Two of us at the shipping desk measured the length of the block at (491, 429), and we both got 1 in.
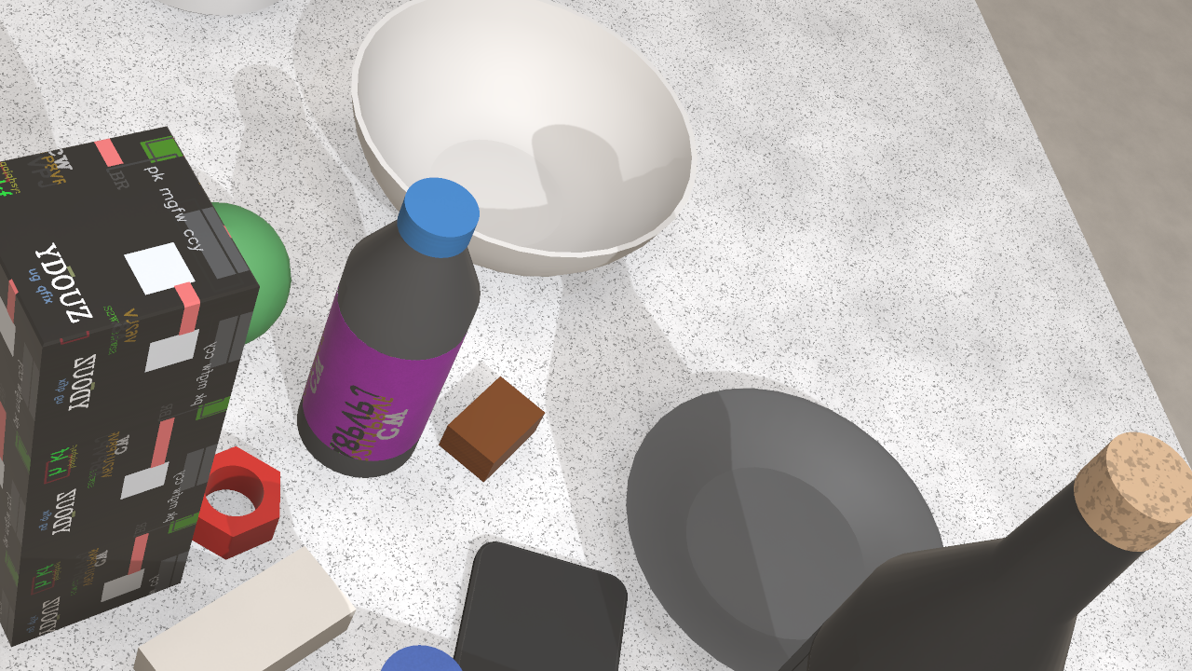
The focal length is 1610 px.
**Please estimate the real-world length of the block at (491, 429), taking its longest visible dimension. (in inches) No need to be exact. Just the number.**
1

